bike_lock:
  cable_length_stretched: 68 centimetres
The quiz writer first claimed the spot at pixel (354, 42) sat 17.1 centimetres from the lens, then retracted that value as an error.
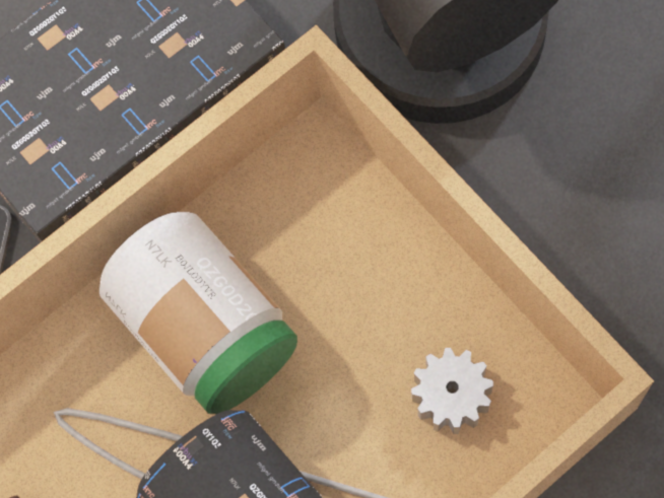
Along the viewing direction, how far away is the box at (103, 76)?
Approx. 98.9 centimetres.
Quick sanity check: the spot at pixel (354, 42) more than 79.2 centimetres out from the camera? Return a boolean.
True
